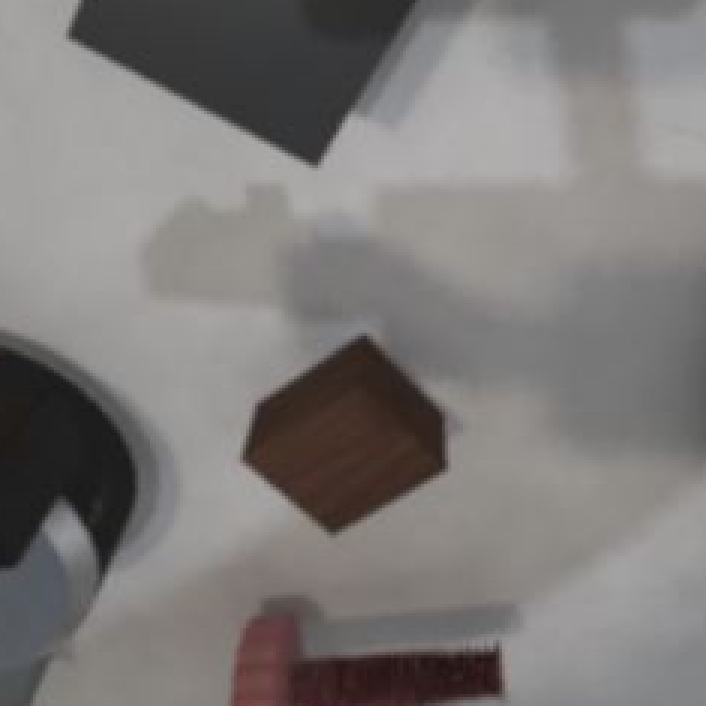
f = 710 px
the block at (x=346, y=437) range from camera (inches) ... 6.8
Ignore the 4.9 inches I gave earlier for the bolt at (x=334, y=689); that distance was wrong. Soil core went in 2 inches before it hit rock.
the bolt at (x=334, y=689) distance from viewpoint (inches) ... 8.8
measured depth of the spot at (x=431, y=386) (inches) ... 7.3
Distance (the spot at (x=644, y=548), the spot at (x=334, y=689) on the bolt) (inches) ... 3.8
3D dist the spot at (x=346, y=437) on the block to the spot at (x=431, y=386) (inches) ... 1.1
